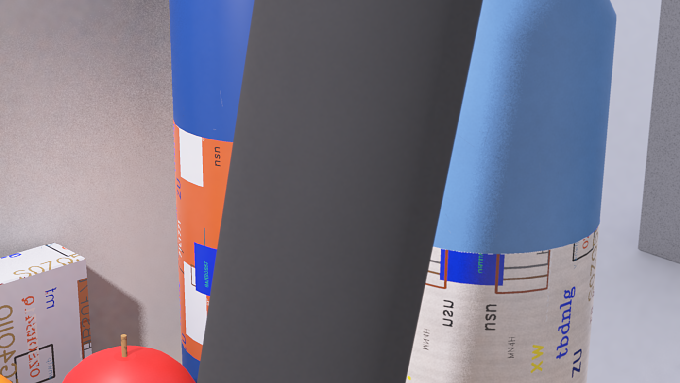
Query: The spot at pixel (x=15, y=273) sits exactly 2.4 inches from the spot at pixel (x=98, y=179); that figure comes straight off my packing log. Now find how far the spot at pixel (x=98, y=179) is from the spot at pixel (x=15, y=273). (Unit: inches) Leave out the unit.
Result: 2.4
